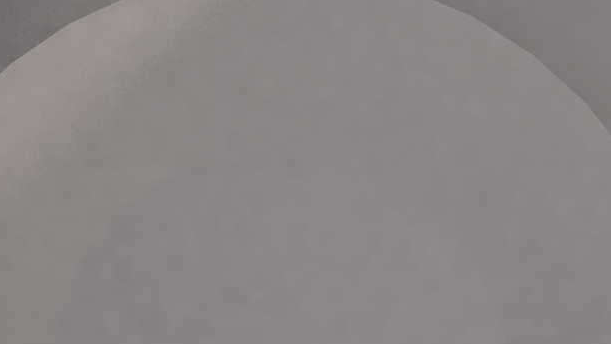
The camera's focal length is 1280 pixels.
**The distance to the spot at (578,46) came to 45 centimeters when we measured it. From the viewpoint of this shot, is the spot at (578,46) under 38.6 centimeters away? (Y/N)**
N

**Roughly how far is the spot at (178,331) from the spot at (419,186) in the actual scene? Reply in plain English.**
I get 9.4 centimeters.

